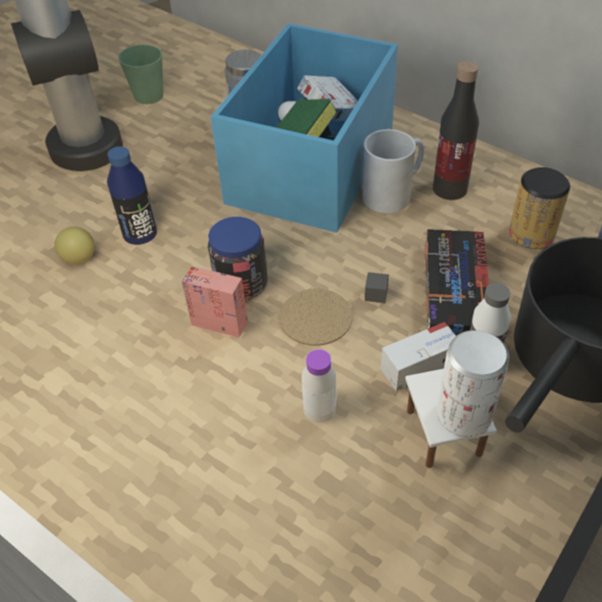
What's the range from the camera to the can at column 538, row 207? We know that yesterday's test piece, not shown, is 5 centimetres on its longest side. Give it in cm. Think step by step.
True span ~ 7.2 cm
Edges: (515, 202), (562, 213)
Apparent span = sqrt((562 - 515)**2 + (213 - 202)**2) = 48 px
Focal length ~ 740 px
Depth = focal length * true span / apparent span = 740 * 7.2 / 48 = 111.0 cm
